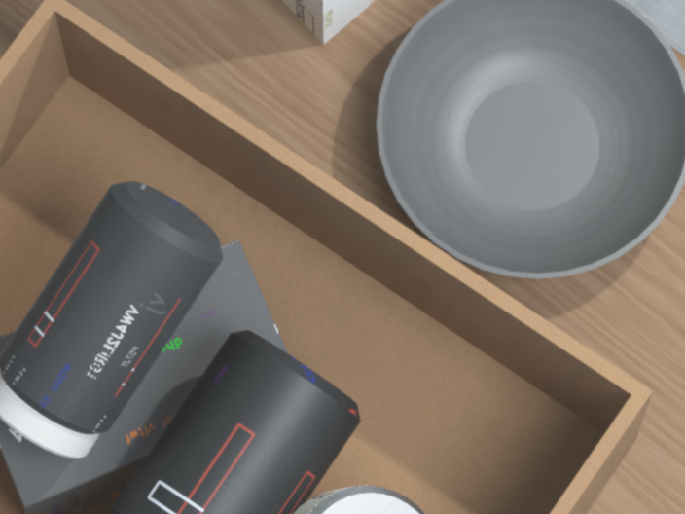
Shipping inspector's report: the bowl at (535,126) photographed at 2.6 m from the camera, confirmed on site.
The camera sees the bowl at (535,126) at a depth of 2.6 m.
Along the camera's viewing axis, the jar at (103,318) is 2.4 m out.
